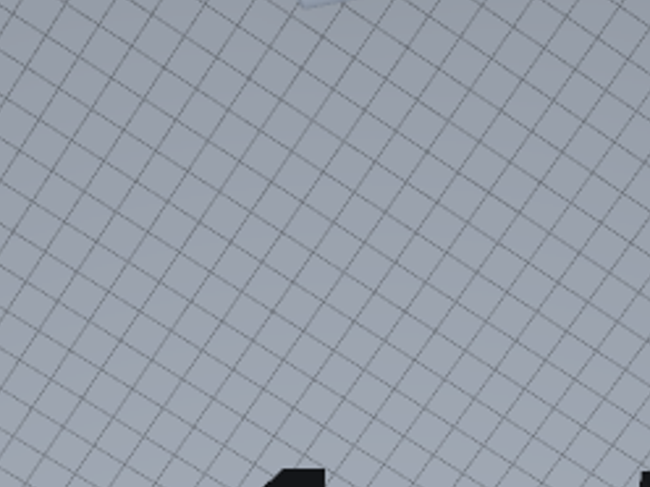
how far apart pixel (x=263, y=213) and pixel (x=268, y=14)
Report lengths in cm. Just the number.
4.9

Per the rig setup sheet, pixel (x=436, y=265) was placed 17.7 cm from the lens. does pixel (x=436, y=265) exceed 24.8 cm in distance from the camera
No.

